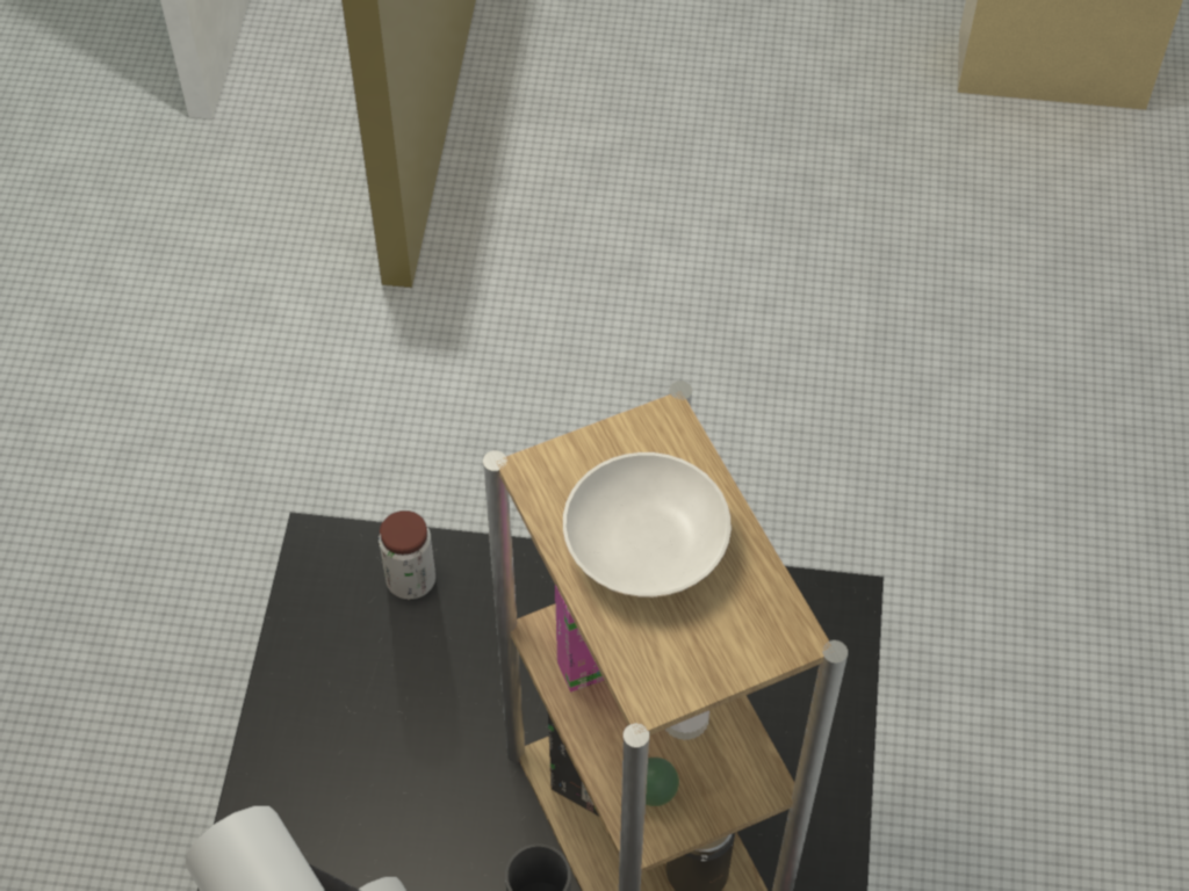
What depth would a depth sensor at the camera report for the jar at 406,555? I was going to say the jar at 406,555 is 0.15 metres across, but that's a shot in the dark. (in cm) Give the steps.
Actual span ~ 6.0 cm
Opposite edges: (382, 558), (431, 550)
Span in pixels = sqrt((431 - 382)**2 + (558 - 550)**2) = 50 px
Focal length ~ 2000 px
Depth = focal length * actual span / span in pixels = 2000 * 6.0 / 50 = 240.0 cm
